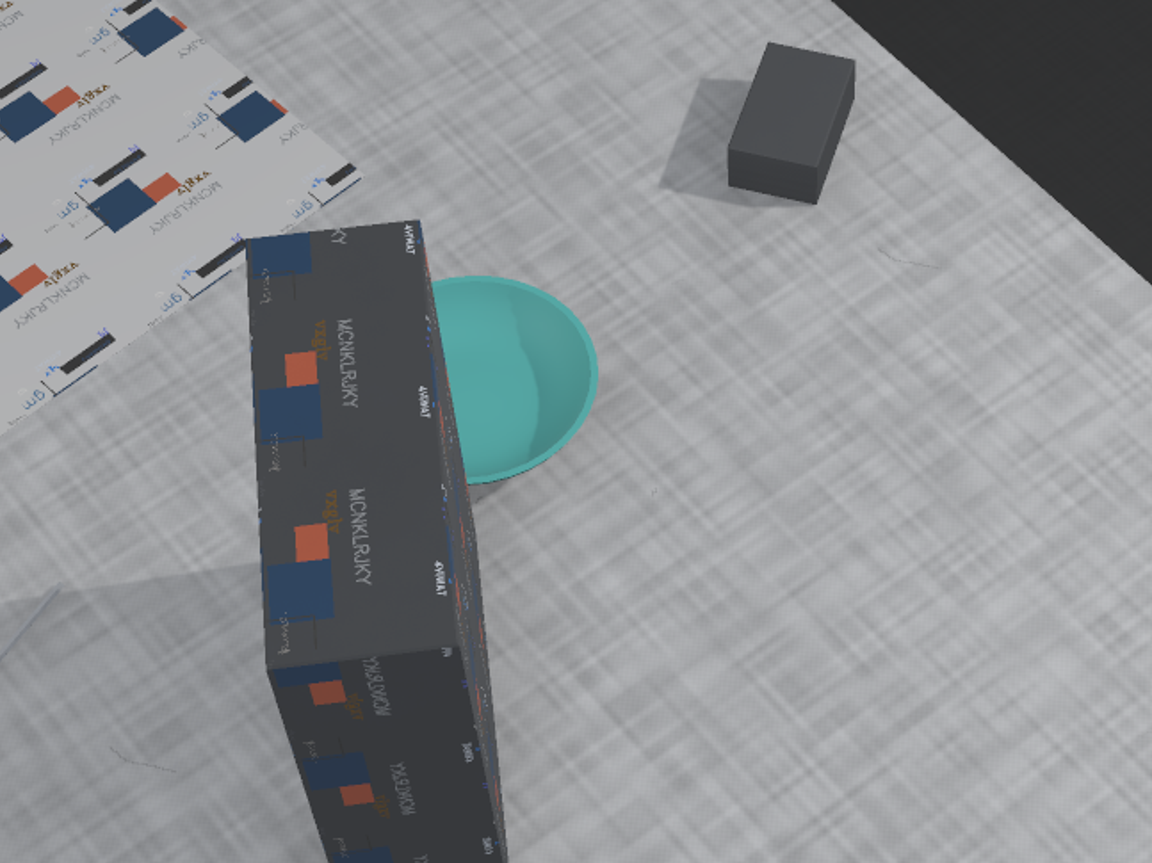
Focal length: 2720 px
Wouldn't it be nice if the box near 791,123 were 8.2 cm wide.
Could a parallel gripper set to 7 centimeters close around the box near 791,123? yes
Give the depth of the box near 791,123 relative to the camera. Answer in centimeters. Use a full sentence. Seen from the camera, the box near 791,123 lies at a depth of 114 centimeters.
